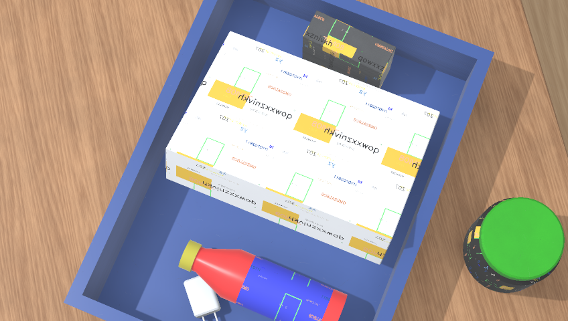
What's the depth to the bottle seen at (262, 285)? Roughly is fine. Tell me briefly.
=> 98 centimetres.
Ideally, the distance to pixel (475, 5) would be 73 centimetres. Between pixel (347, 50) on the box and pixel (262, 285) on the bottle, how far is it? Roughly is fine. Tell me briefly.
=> Roughly 26 centimetres in a straight line.
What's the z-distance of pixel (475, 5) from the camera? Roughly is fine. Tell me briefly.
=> It's about 111 centimetres away.
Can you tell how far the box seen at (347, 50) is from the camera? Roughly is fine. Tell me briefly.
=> 102 centimetres, roughly.
